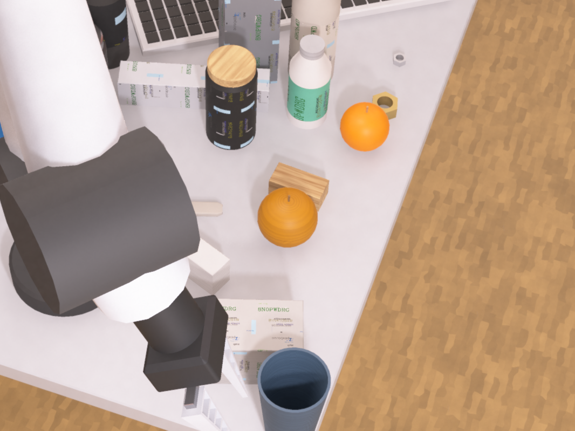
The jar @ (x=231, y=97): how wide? Around 0.06 metres, I'd say.
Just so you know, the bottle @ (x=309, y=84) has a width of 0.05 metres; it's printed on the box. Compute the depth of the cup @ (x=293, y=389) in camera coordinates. That's 1.41 metres.
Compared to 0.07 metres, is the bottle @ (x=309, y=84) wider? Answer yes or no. No
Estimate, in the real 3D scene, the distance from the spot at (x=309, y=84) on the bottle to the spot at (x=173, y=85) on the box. Straight line: 0.17 metres.
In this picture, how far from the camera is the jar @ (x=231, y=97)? That's 1.55 metres.
